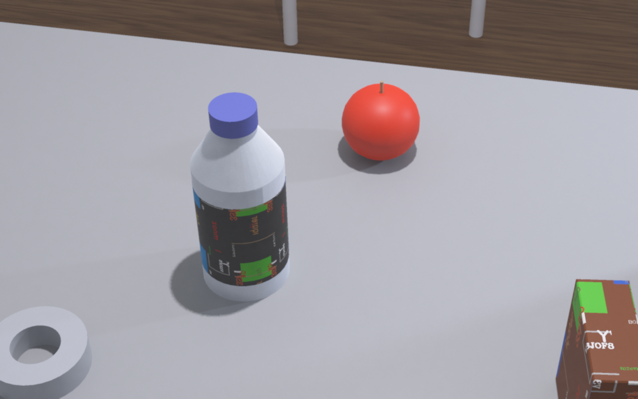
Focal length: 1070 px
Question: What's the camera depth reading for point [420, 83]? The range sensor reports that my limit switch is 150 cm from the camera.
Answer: ~91.2 cm

